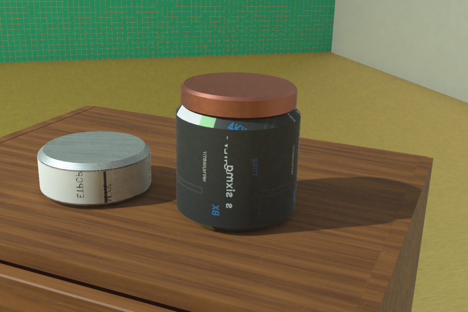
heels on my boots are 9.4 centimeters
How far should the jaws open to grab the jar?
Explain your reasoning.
Depth ≈ 41.4 cm
Edge pixels: (176, 152), (298, 152)
Size in pixels = 298 − 176 = 122 px
Focal length ≈ 600 px
Actual size = depth × size in pixels / focal length = 41.4 × 122 / 600 = 8.4 cm
